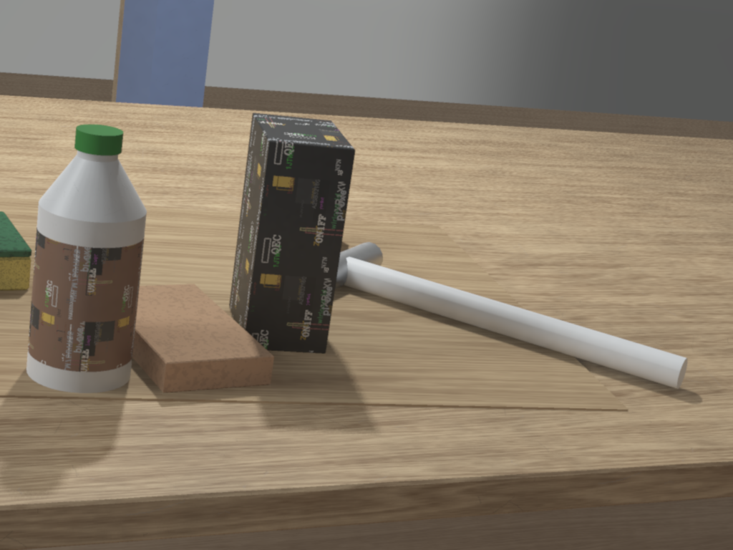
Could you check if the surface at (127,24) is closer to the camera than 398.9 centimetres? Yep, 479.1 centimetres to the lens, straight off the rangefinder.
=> no
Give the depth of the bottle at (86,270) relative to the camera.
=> 115.2 centimetres
